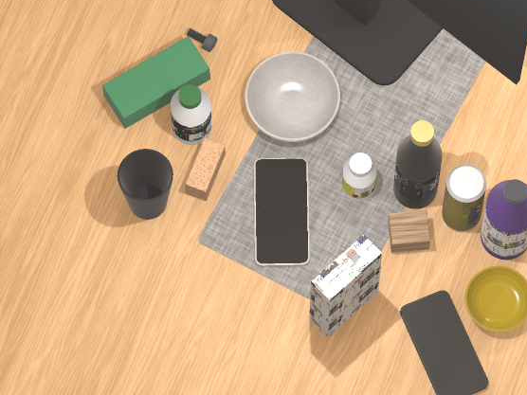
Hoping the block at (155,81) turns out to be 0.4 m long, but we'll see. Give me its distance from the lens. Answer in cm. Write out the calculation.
Real size ~ 14.0 cm
Opposite edges: (111, 108), (201, 56)
Size in the image = sqrt((201 - 111)**2 + (108 - 56)**2) = 104 px
Focal length ~ 3480 px
Distance from the camera = focal length * real size / size in the image = 3480 * 14.0 / 104 = 468.5 cm
